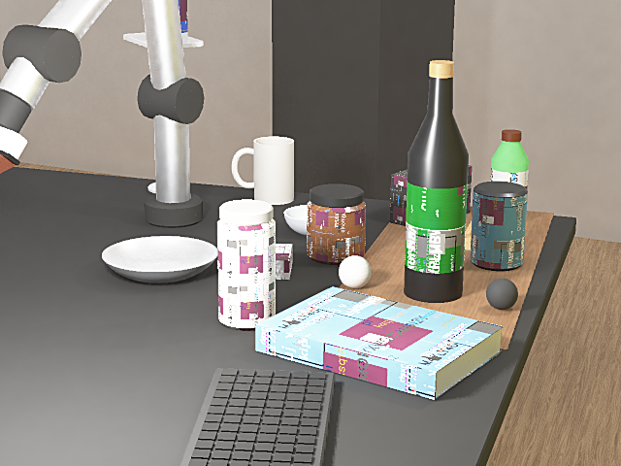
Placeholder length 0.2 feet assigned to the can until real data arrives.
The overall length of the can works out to 0.4 feet.
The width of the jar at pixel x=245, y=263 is 0.2 feet.
